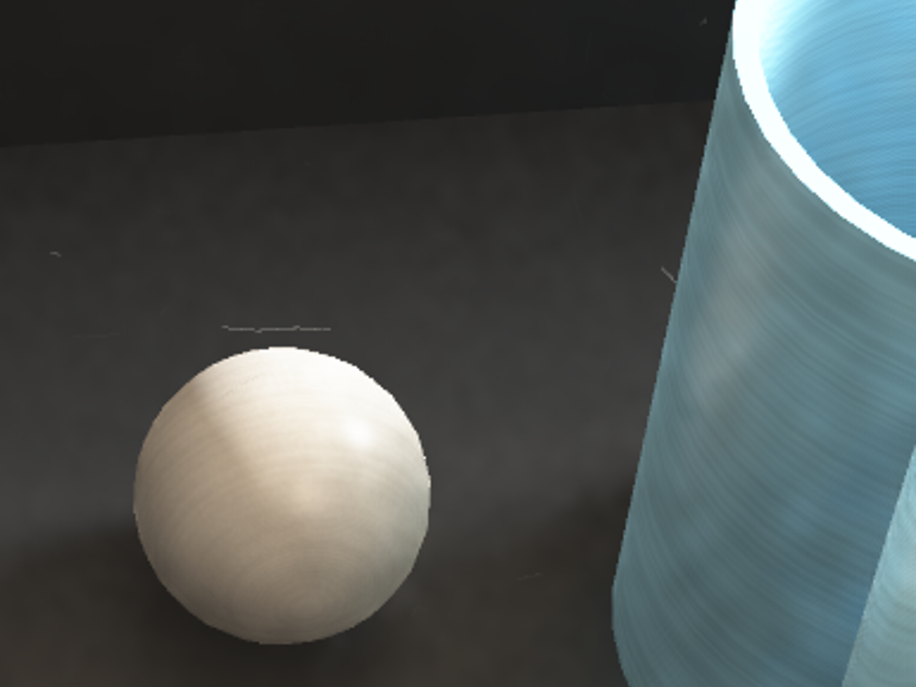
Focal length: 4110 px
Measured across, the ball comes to 39 millimeters.
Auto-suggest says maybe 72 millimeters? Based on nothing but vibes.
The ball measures 39 millimeters across.
